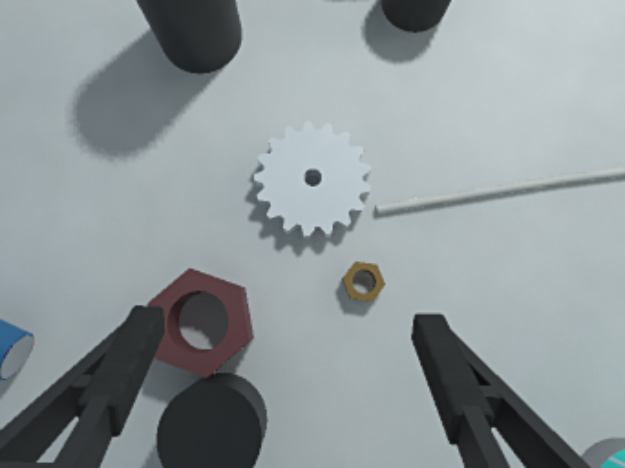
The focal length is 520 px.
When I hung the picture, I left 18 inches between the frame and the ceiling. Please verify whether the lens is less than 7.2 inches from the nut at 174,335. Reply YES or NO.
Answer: NO
